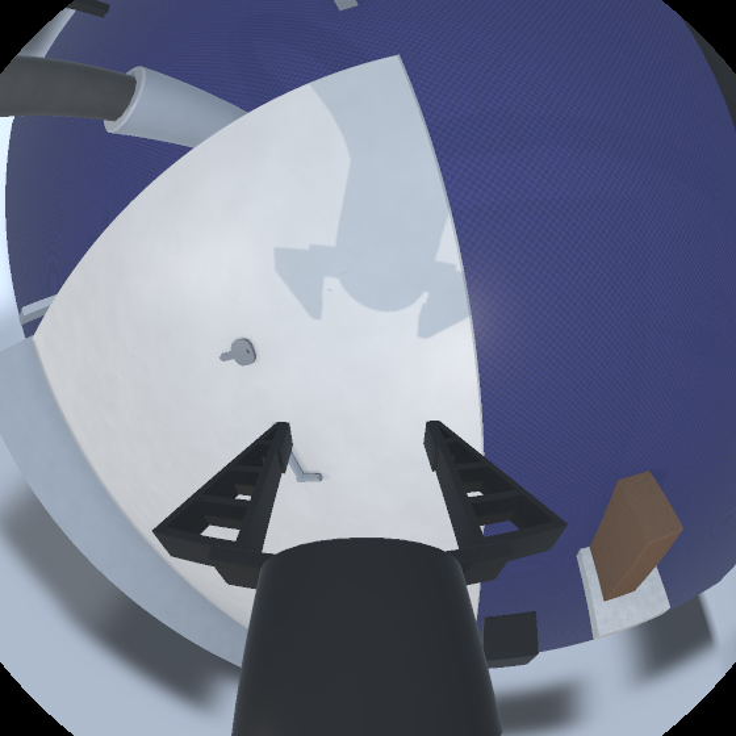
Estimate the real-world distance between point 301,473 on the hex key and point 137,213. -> 34.5 centimetres
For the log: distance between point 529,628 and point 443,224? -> It's about 264.4 centimetres.
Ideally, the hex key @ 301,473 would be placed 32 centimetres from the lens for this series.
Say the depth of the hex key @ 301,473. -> The depth is 29.5 centimetres.
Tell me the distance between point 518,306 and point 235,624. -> Estimated: 178.6 centimetres.
